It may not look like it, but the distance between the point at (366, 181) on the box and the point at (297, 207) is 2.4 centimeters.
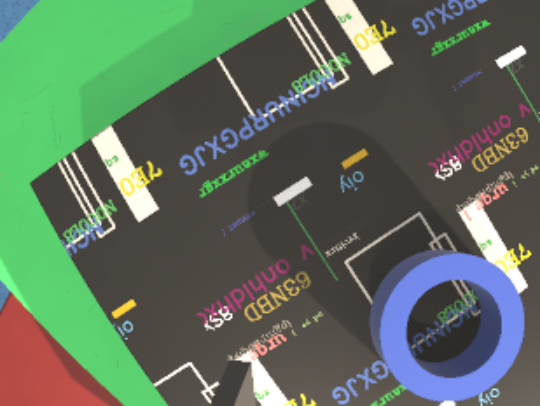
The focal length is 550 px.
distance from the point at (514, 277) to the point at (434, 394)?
5.2 centimeters
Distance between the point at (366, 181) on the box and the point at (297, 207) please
2.4 centimeters
